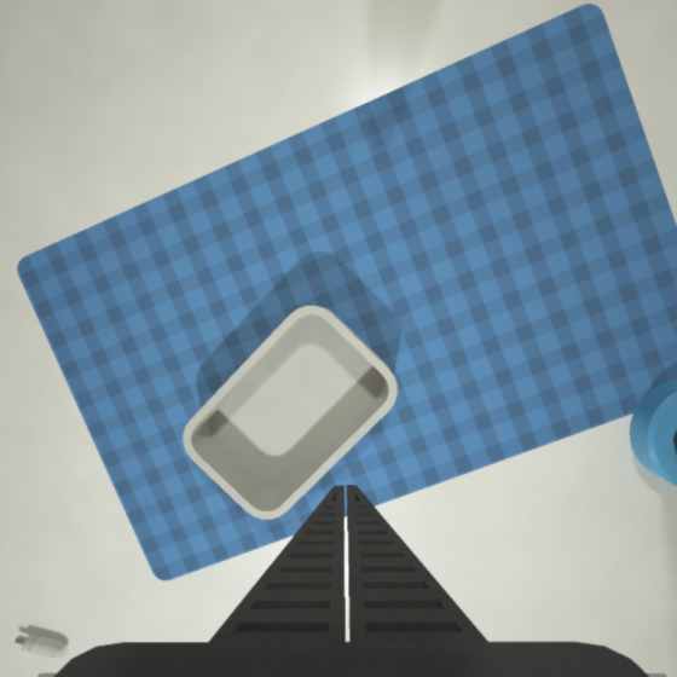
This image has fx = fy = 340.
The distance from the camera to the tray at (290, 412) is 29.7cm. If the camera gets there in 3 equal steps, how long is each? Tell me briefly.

Going by the figure you gave, it's 9.9cm.

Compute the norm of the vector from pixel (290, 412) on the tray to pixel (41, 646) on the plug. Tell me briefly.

It comes to 32.4cm.

